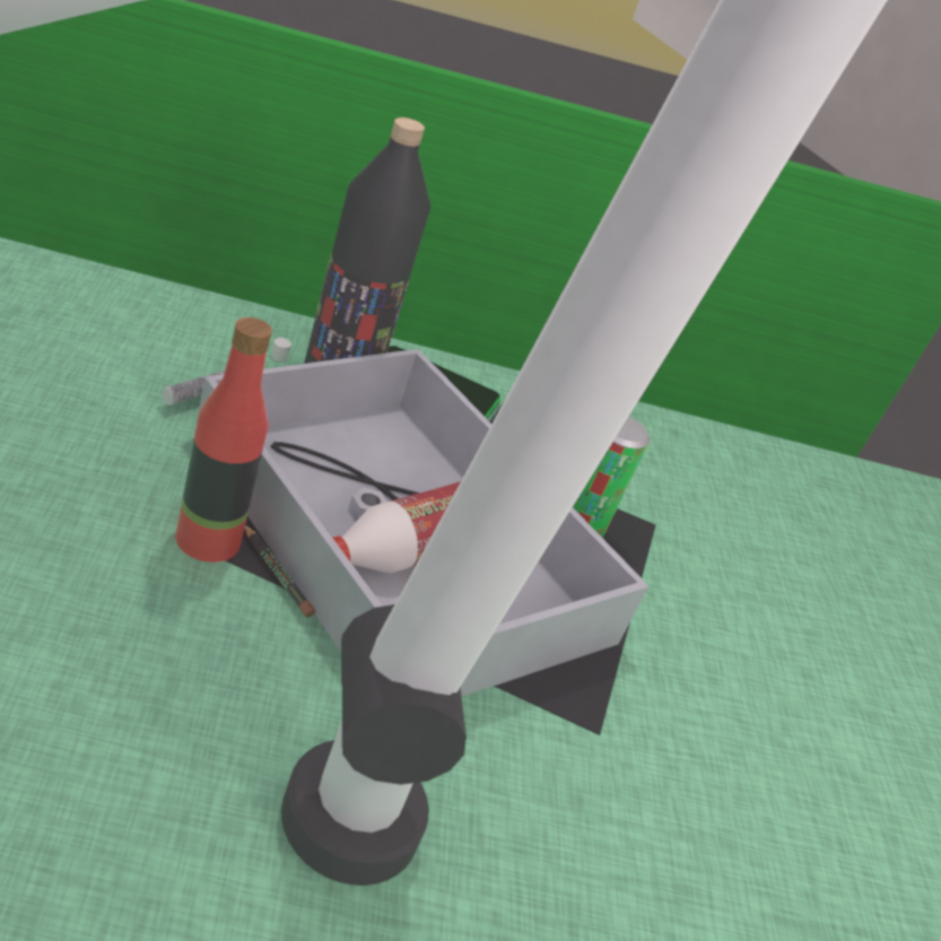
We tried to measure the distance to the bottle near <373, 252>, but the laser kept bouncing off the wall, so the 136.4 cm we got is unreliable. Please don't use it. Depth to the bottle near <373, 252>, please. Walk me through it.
Real size ~ 8.5 cm
Endpoints: (335, 235), (415, 256)
Apparent size = sqrt((415 - 335)**2 + (256 - 235)**2) = 83 px
Focal length ~ 1130 px
Depth = focal length * real size / apparent size = 1130 * 8.5 / 83 = 115.7 cm
